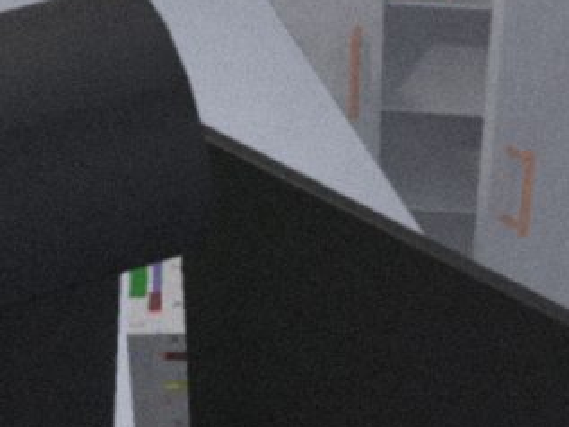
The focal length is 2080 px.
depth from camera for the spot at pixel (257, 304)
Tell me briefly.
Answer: Along the camera's viewing axis, the spot at pixel (257, 304) is 93.8 centimetres out.
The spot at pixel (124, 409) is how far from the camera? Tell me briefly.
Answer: Seen from the camera, the spot at pixel (124, 409) lies at a depth of 136.2 centimetres.
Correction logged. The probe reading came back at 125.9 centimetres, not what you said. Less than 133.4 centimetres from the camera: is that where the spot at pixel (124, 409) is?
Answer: yes
